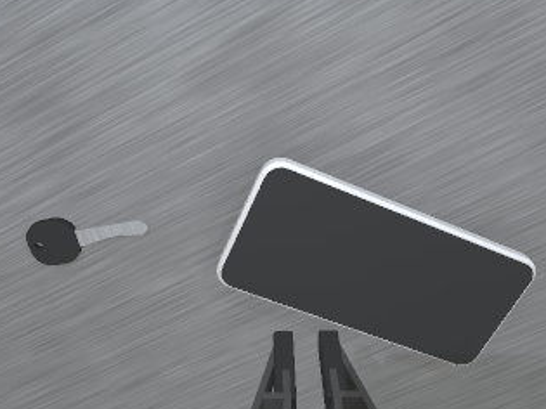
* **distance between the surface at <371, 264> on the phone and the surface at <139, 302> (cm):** 11.4
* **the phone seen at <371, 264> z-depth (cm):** 23.3
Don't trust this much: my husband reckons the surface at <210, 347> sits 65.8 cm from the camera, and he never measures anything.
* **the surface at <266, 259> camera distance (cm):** 23
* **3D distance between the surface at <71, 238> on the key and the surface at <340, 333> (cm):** 13.8
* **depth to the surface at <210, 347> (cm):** 26.3
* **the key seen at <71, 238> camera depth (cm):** 23
